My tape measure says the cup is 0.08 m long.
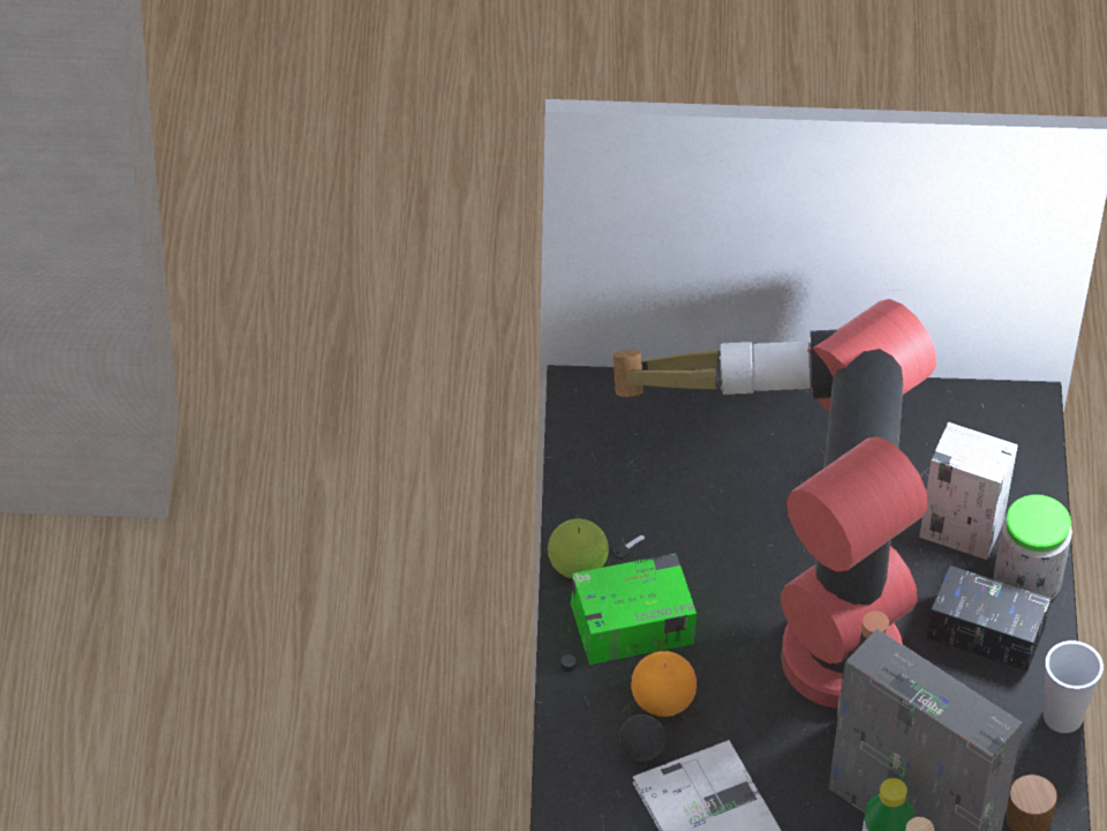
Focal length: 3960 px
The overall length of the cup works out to 0.08 m.
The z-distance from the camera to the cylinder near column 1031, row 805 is 3.33 m.
